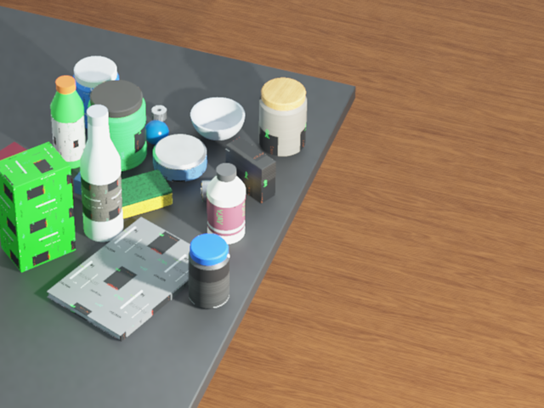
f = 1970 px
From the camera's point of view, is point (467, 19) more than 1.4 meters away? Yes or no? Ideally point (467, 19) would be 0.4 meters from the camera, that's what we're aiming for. yes
